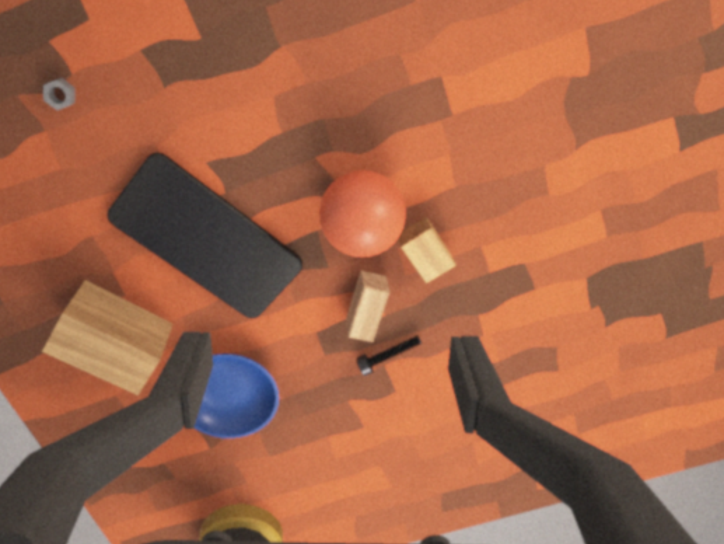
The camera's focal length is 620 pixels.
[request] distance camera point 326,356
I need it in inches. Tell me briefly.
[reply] The camera sees point 326,356 at a depth of 22.6 in.
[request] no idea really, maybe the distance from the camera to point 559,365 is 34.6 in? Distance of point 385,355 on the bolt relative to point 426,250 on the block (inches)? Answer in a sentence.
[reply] From point 426,250 on the block to point 385,355 on the bolt it is 4.5 in.
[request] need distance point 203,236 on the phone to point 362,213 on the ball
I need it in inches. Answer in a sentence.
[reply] The vector from point 203,236 on the phone to point 362,213 on the ball has a length of 5.6 in.
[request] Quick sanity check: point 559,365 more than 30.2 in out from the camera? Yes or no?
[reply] No
